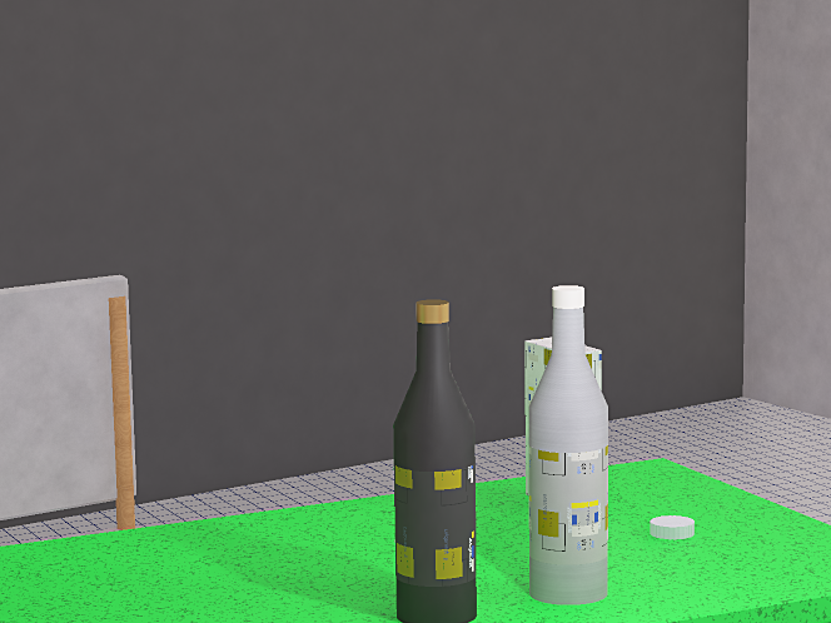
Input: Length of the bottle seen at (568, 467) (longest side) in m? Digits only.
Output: 0.31
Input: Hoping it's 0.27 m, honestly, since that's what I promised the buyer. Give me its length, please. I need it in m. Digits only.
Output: 0.31
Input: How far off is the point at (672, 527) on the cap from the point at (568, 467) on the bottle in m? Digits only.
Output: 0.29
